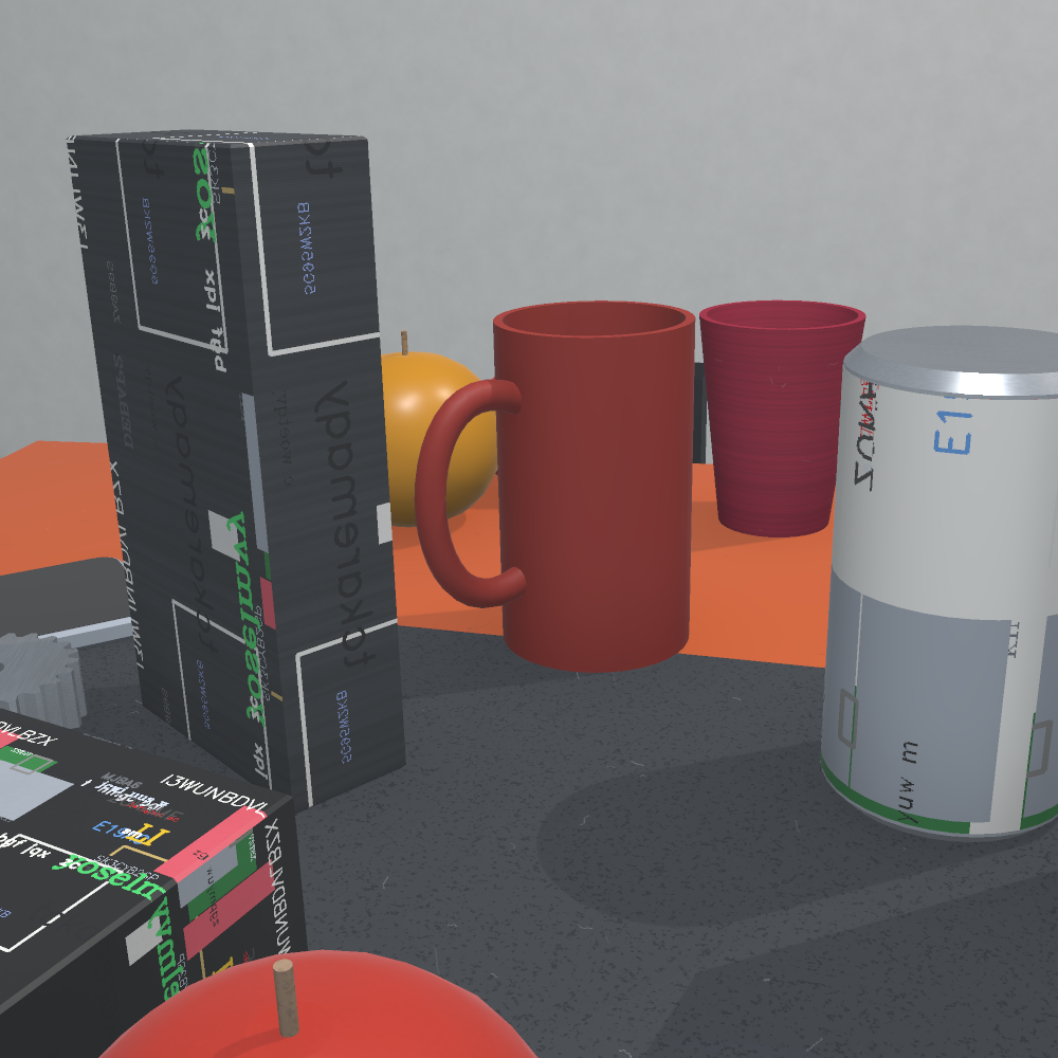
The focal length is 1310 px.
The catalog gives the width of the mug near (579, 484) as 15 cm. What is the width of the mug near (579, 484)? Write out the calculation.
True span = 15.0 cm (as stated)
There's nothing to calculate: the width is 15.0 cm.
